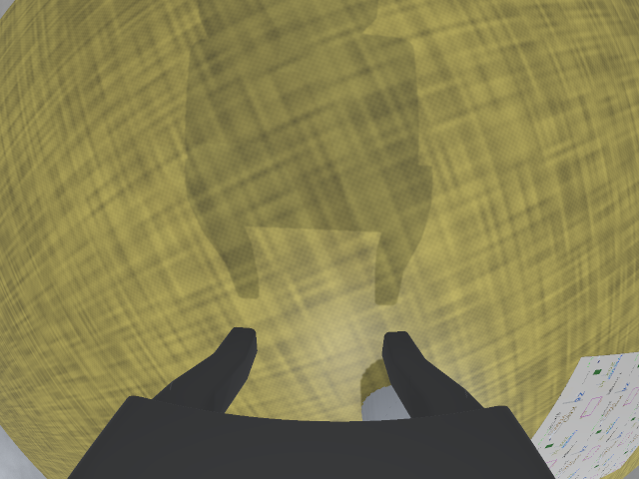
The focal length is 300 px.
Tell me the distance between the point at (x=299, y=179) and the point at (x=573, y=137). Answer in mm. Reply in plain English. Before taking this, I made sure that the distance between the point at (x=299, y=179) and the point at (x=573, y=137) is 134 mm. The segment joining the point at (x=299, y=179) and the point at (x=573, y=137) has a length of 134 mm.
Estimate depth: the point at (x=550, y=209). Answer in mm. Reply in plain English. The camera is separated from the point at (x=550, y=209) by 114 mm.
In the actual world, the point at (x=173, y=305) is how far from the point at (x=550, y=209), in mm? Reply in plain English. The 3D distance between the point at (x=173, y=305) and the point at (x=550, y=209) comes to 185 mm.
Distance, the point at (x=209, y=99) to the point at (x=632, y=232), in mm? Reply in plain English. Measured in 3D, the distance from the point at (x=209, y=99) to the point at (x=632, y=232) is 240 mm.
